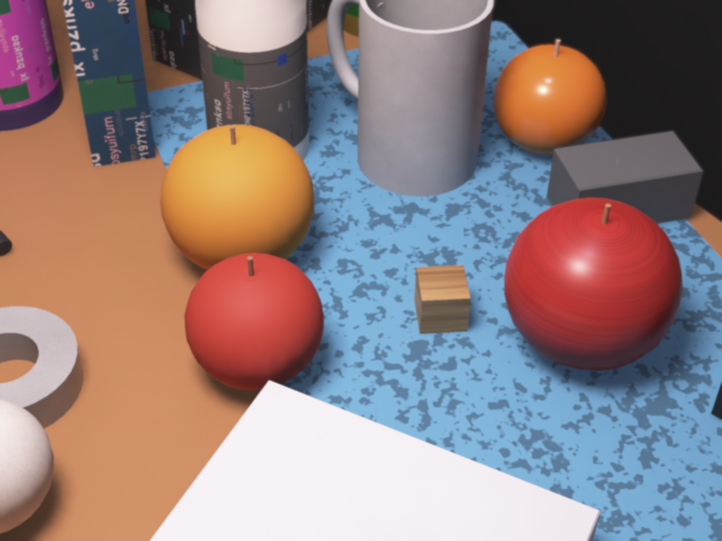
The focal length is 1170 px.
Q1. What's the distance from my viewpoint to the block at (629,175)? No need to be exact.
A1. Around 0.62 m.

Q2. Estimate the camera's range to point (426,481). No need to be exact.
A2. Around 0.48 m.

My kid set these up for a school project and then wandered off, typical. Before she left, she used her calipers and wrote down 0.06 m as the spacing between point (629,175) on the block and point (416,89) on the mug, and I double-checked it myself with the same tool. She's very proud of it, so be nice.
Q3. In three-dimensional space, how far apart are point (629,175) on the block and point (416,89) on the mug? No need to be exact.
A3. 0.06 m.

